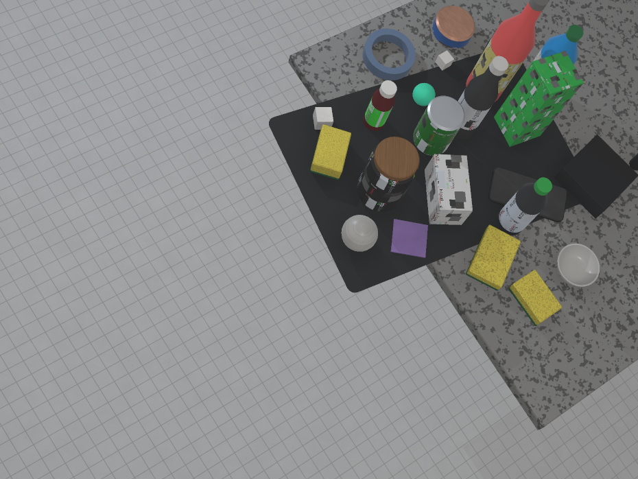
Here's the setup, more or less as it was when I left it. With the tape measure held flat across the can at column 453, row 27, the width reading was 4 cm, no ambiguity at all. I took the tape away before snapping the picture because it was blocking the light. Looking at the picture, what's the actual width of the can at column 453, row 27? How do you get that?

True size = 4.0 cm (from the question)
There's nothing to calculate: the width is 4.0 cm.
